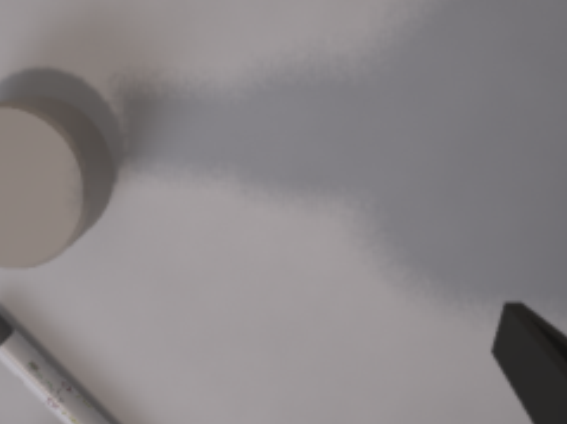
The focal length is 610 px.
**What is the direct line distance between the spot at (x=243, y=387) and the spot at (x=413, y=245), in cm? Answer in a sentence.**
They're about 7.2cm apart.

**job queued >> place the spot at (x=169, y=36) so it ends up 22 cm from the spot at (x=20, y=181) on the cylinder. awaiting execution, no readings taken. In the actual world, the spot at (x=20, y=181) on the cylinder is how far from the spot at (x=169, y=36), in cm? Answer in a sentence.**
It comes to 6.1cm.

